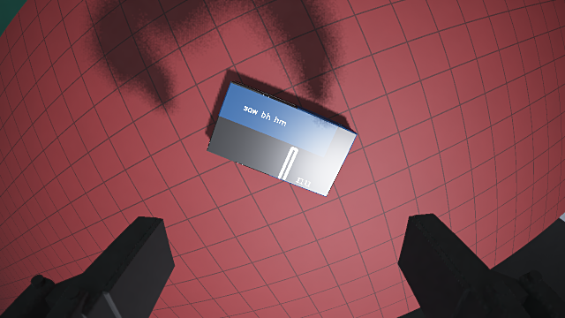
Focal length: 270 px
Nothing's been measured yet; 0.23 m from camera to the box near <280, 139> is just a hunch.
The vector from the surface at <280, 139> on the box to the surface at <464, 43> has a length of 0.171 m.
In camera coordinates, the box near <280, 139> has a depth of 0.174 m.
